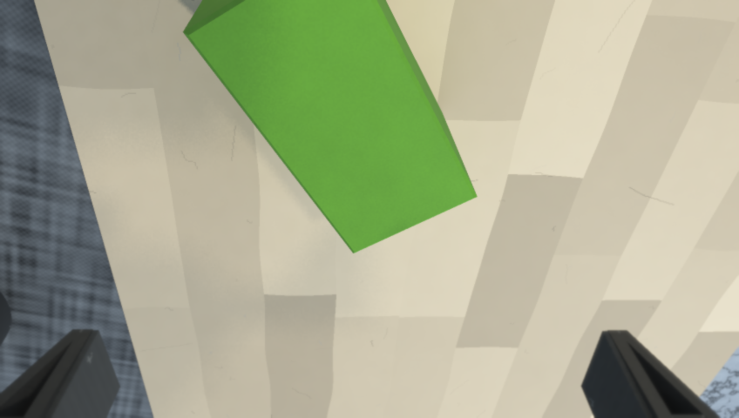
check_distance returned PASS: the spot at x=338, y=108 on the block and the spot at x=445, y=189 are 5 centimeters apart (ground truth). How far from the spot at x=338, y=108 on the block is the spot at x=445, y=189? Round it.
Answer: 5 centimeters
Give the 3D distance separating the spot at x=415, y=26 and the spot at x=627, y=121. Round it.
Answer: approx. 12 centimeters
